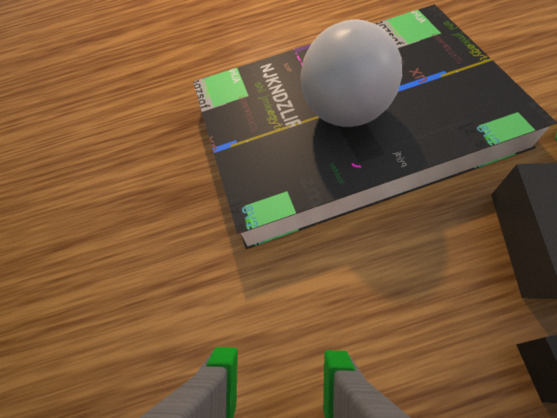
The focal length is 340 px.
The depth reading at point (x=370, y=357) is 19.9 centimetres.
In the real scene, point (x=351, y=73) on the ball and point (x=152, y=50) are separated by 26.7 centimetres, point to point.
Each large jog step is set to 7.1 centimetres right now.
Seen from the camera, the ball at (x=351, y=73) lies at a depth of 19.7 centimetres.
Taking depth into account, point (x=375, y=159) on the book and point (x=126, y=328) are 20.4 centimetres apart.
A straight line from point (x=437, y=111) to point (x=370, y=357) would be 17.8 centimetres long.
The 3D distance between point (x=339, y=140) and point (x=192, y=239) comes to 13.1 centimetres.
